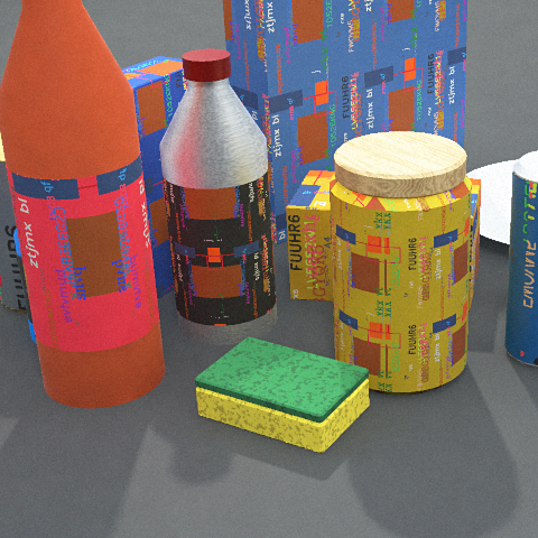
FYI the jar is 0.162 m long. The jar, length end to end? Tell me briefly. Along its longest axis, the jar measures 0.162 m.
